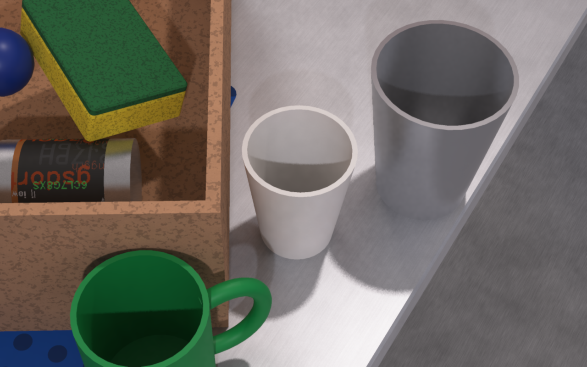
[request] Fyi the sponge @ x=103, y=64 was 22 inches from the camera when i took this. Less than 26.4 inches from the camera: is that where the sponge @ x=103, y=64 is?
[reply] Yes.
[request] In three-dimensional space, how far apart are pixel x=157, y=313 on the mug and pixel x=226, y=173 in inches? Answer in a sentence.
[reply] Measured in 3D, the distance from pixel x=157, y=313 on the mug to pixel x=226, y=173 is 3.6 inches.
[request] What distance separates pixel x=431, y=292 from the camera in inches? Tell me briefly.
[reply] Along the camera's viewing axis, pixel x=431, y=292 is 59.5 inches out.
